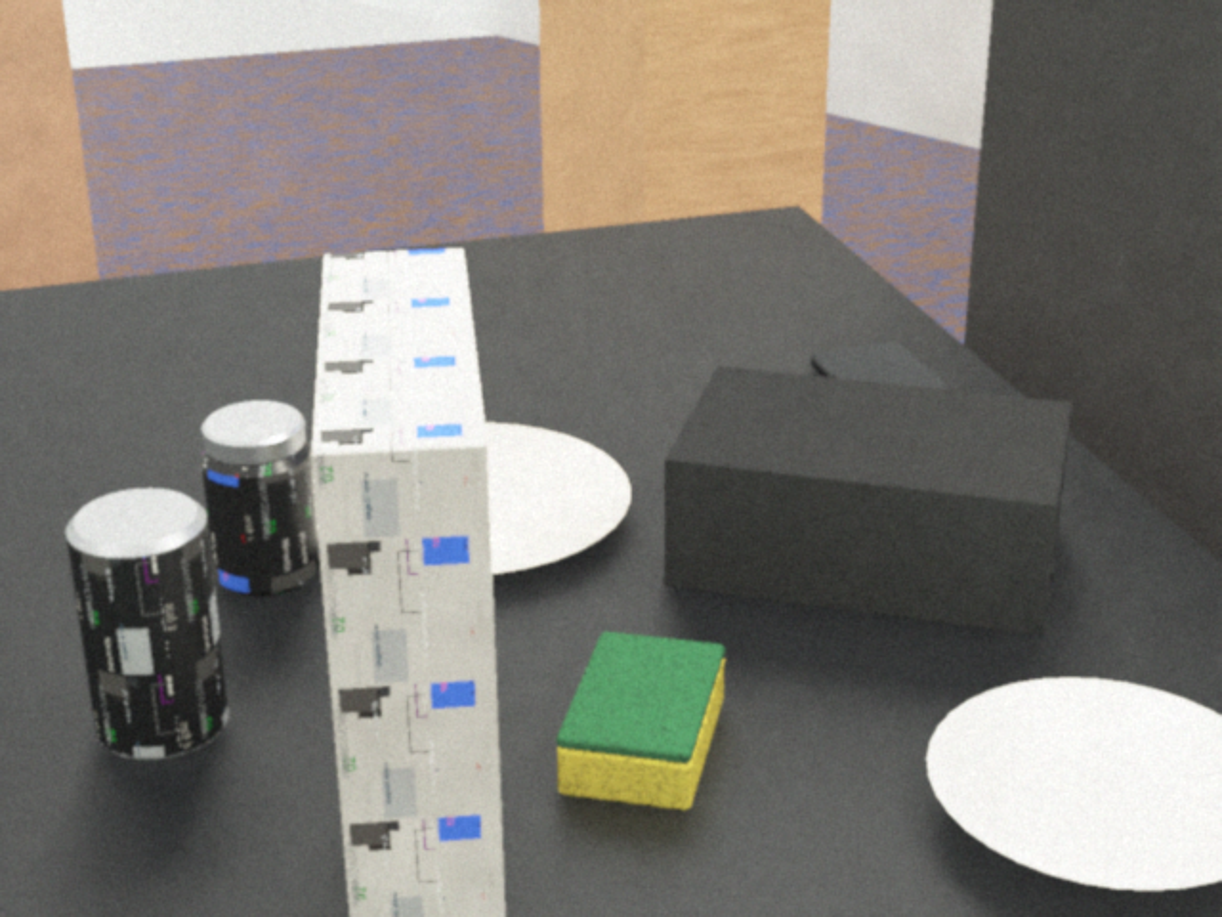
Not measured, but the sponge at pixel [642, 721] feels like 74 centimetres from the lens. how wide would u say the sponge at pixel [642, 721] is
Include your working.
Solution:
Distance ≈ 93.8 cm
Edges: (569, 710), (713, 728)
Span in the image = √((713 - 569)² + (728 - 710)²) = 145 px
Focal length ≈ 1930 px
Real span = distance × span in the image / focal length = 93.8 × 145 / 1930 = 7.0 cm
